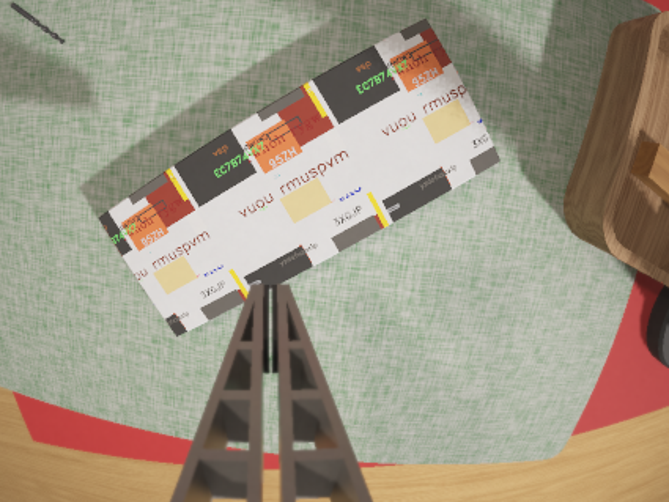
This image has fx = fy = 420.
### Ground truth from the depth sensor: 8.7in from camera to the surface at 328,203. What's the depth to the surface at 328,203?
8.7in, going by the figure you gave.

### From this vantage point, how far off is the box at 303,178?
That's 8.5in.

